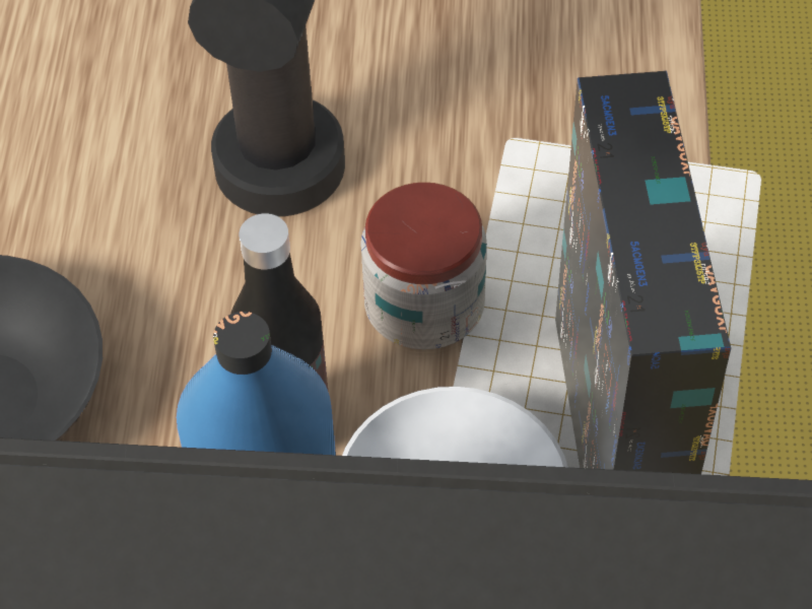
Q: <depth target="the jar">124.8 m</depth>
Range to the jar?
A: It looks closer to 124.8 cm, so I'd double-check that 124.8 m.
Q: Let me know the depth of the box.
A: 102.6 cm.
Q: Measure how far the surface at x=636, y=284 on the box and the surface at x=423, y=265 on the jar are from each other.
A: 25.3 cm.
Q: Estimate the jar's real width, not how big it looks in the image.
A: 8.7 cm.
